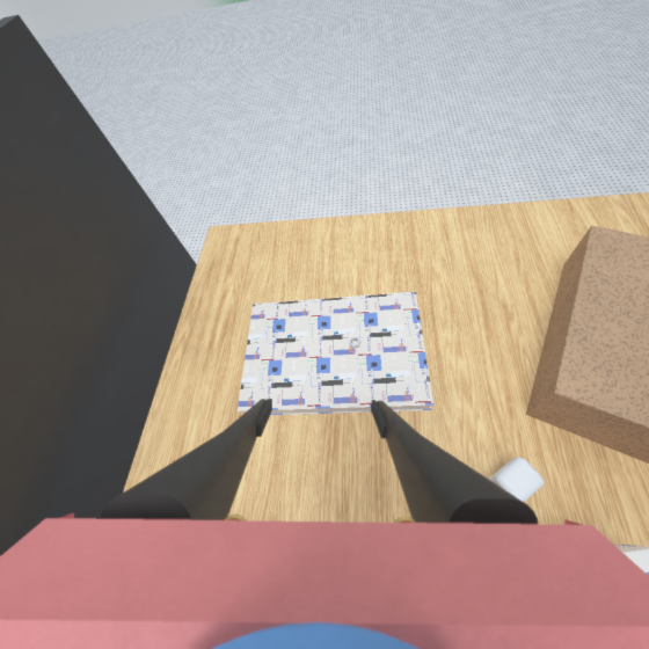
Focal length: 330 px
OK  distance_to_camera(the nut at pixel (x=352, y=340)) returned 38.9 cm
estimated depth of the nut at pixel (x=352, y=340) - 38.9 cm.
